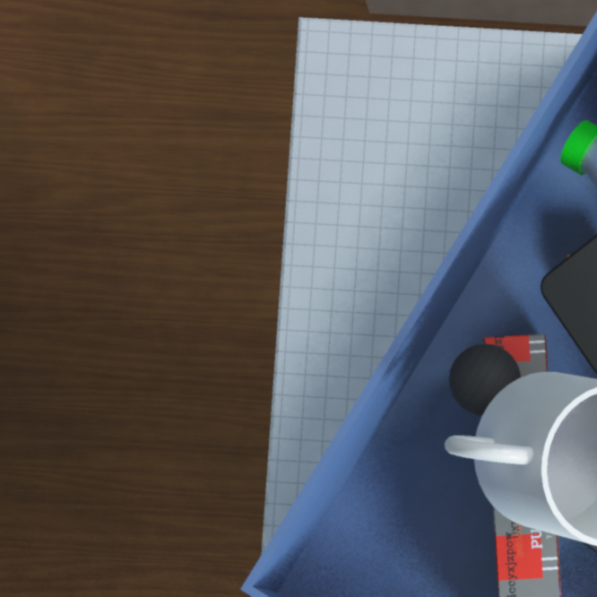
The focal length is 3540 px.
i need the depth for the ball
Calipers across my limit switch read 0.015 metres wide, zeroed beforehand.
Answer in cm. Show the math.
True size ≈ 4.0 cm
Edge pixels: (455, 399), (505, 350)
Size in the image = √((505 - 455)² + (399 - 350)²) = 70 px
Distance = focal length × true size / size in the image = 3540 × 4.0 / 70 = 202.3 cm
